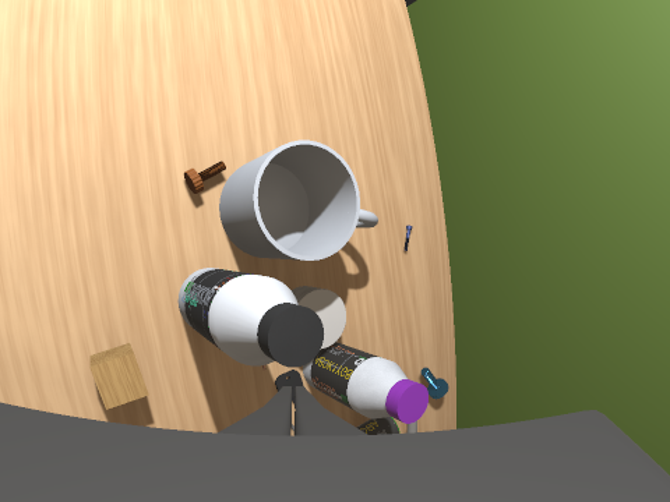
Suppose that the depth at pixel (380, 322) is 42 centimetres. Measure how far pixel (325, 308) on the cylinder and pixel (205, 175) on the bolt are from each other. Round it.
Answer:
15 centimetres
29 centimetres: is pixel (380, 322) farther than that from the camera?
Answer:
yes
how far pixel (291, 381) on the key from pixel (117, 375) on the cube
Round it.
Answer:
16 centimetres
